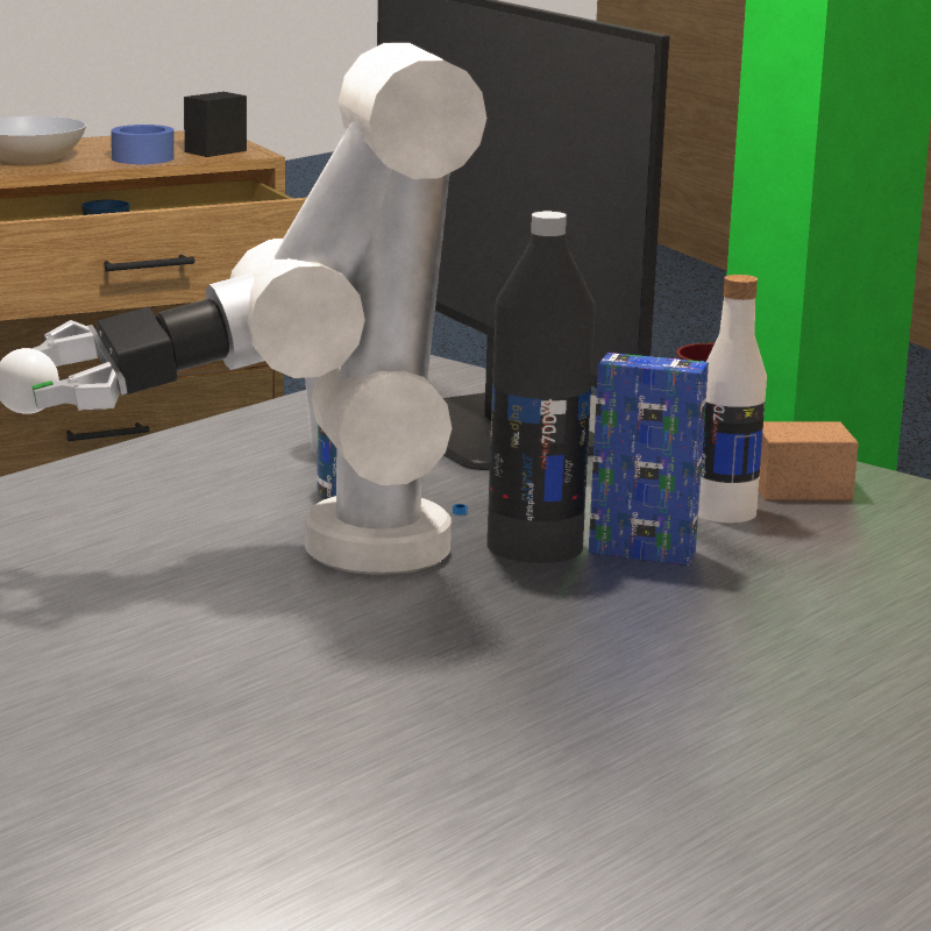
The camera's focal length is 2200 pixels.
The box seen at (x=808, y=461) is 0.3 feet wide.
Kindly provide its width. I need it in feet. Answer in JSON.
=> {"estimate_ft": 0.3}
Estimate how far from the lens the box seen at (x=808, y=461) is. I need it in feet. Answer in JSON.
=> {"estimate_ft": 7}
